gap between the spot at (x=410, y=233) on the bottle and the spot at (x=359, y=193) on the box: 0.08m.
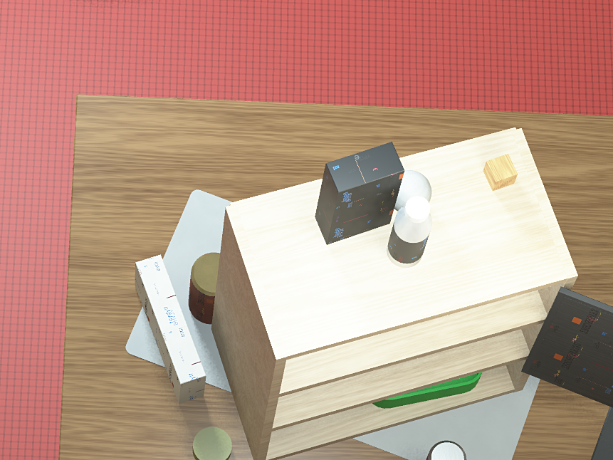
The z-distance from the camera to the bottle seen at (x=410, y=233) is 2.91m.
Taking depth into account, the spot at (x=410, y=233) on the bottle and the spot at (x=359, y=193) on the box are 0.08m apart.
